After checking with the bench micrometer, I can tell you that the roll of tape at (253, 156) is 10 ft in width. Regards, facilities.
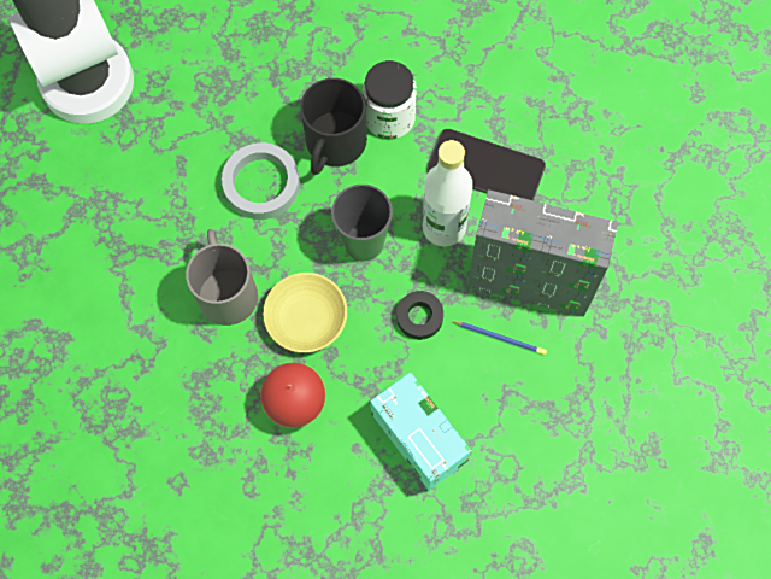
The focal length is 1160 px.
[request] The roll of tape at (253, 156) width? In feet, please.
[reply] It looks closer to 0.3 ft, so I'd double-check that 10 ft.
